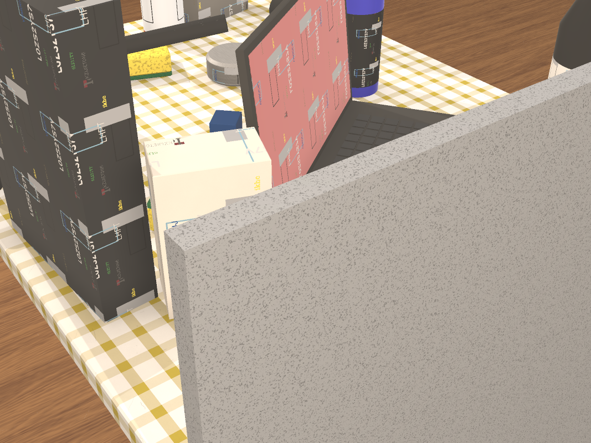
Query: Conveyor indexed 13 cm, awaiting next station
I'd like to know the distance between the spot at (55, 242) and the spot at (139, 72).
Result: 46.1 cm
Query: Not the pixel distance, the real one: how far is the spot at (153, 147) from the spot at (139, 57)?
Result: 49.7 cm
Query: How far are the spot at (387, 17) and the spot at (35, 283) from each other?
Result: 279.5 cm
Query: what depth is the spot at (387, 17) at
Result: 331.4 cm
